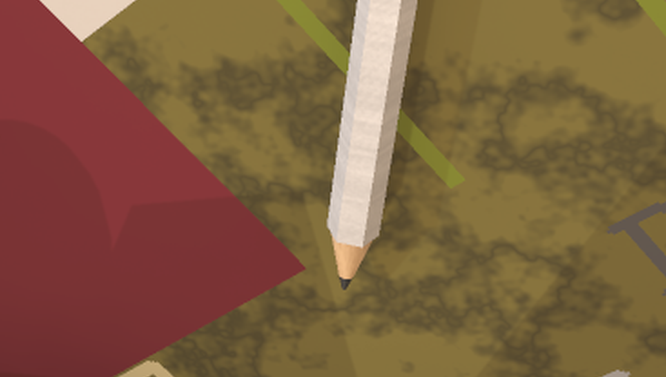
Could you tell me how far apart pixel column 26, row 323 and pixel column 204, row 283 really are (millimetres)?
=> 48
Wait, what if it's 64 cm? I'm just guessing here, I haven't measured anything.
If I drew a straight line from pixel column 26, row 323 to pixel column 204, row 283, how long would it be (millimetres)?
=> 48
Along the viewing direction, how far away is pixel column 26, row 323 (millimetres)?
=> 313
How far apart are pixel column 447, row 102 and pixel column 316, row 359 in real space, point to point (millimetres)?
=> 76
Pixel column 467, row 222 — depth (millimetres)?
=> 273
